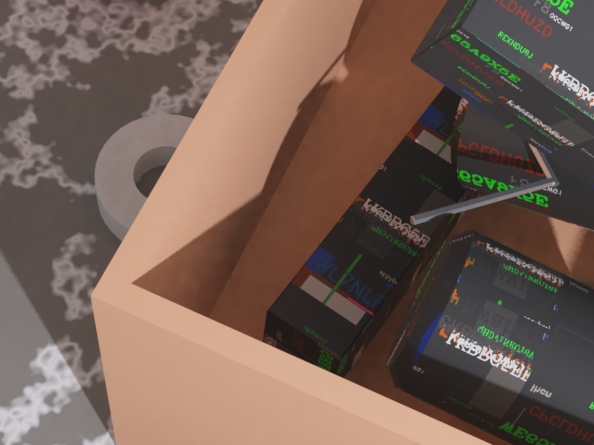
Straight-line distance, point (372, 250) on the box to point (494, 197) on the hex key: 8 centimetres.
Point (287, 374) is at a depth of 43 centimetres.
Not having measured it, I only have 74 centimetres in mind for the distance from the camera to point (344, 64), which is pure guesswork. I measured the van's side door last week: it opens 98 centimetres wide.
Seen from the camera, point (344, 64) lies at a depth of 69 centimetres.
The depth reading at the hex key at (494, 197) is 52 centimetres.
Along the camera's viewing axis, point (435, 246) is 62 centimetres out.
